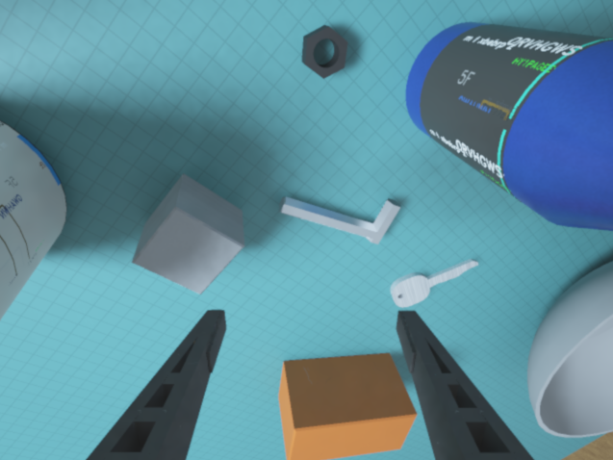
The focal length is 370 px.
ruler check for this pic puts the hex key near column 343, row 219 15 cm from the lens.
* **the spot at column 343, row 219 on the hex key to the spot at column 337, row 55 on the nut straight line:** 6 cm.
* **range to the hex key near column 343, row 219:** 15 cm.
